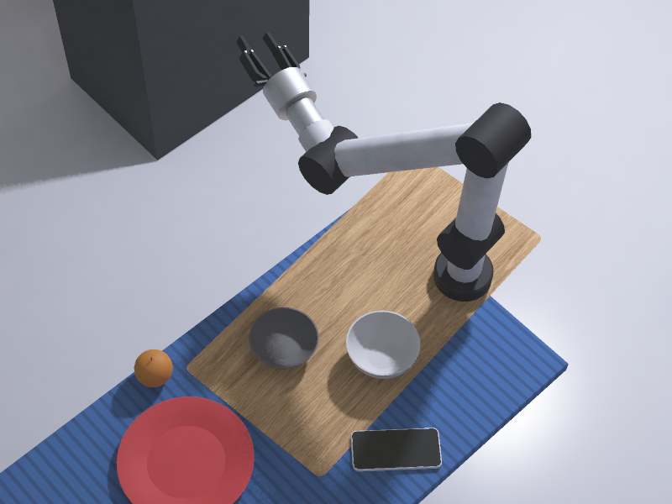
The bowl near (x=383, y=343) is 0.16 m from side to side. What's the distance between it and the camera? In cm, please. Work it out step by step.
True size ≈ 16.0 cm, as given
Endpoints: (346, 344), (420, 344)
Size in pixels = 420 - 346 = 74 px
Focal length ≈ 1260 px
Distance from the camera = focal length · true size / size in pixels = 1260 · 16.0 / 74 = 272.4 cm
